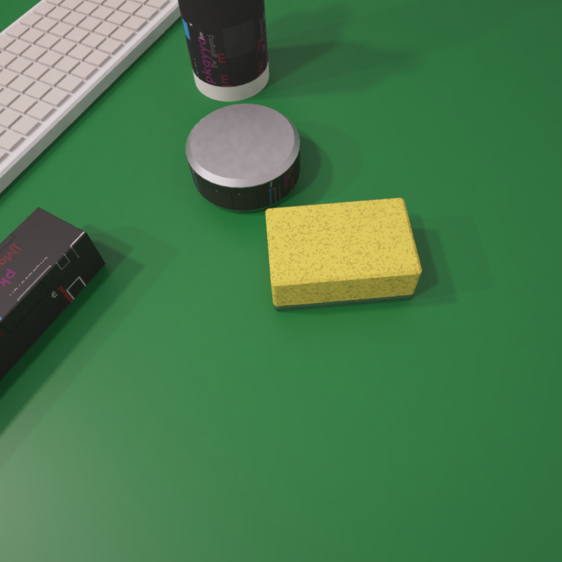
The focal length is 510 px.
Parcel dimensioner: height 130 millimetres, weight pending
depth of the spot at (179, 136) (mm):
432
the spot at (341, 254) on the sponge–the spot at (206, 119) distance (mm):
158
